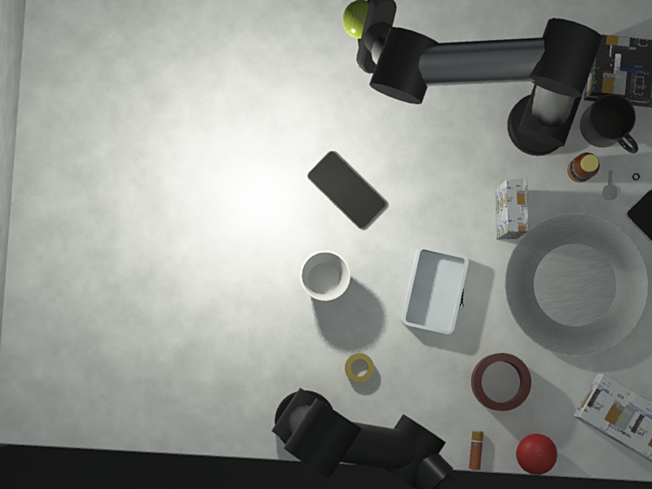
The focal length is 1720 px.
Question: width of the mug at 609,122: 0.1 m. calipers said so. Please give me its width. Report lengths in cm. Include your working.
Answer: Actual size: about 10.0 cm, as given
So the width is 10.0 cm.
